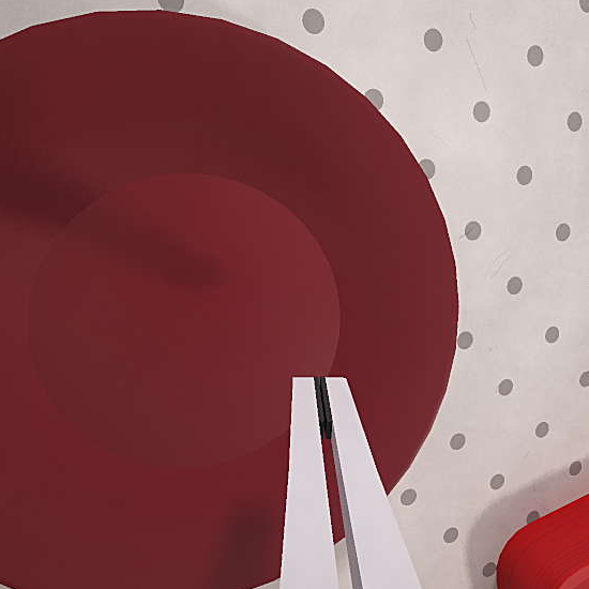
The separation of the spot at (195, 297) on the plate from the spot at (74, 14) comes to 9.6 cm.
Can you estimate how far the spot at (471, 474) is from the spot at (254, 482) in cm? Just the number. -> 10.8
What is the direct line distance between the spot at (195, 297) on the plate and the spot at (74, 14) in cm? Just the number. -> 9.6
